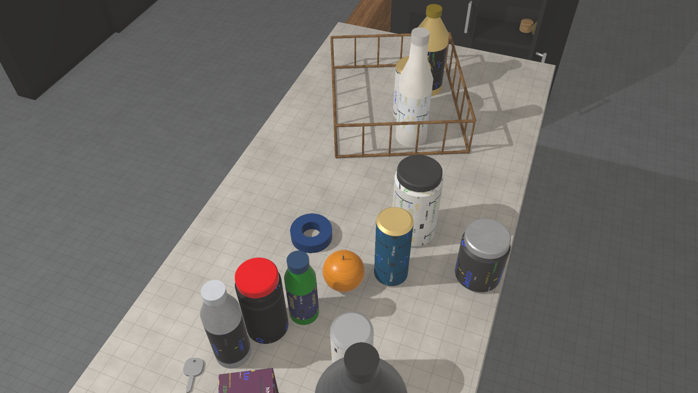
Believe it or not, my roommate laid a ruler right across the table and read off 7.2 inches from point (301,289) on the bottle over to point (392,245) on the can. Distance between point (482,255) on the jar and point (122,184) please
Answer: 83.6 inches.
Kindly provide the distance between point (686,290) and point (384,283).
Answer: 68.3 inches.
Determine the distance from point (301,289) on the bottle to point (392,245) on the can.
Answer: 7.2 inches.
